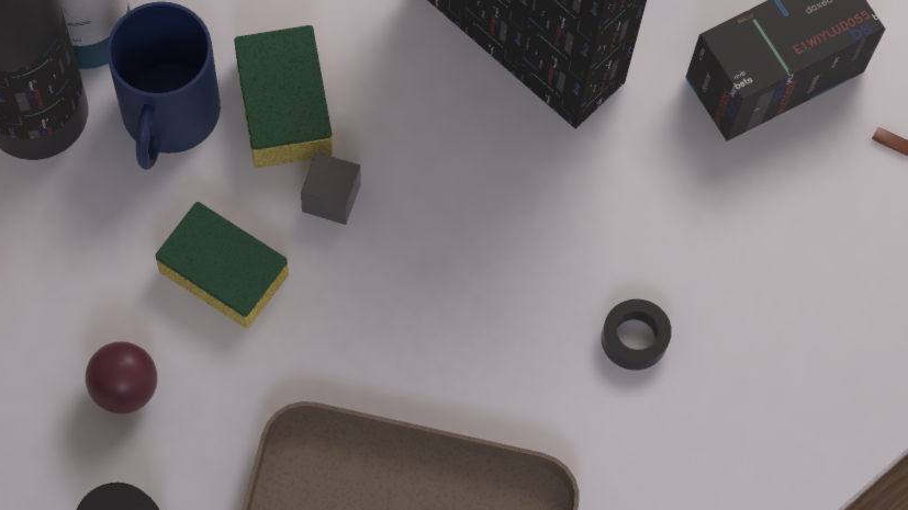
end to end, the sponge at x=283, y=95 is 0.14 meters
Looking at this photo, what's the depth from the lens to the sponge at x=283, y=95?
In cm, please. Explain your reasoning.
True size = 14.0 cm, as given
Opposite edges: (273, 31), (294, 161)
Size in pixels = sqrt((294 - 273)^2 + (161 - 31)^2) = 132 px
Focal length: about 2040 px
Distance from the camera = focal length * true size / size in pixels = 2040 * 14.0 / 132 = 216.4 cm
